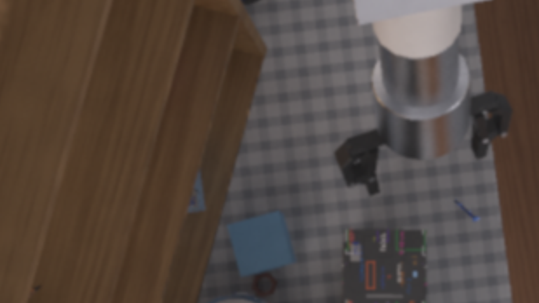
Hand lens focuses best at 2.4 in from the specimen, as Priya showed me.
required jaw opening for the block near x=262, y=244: 1.8 in
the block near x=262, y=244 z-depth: 39.7 in
